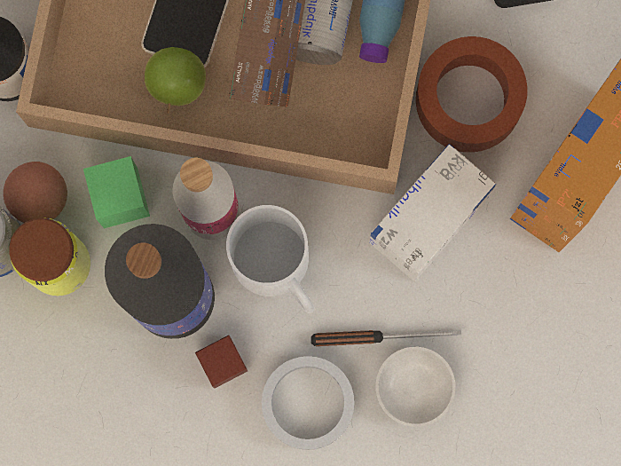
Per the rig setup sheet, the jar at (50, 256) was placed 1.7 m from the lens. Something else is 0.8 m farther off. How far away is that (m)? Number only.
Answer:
2.5
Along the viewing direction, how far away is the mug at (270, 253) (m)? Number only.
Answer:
1.8
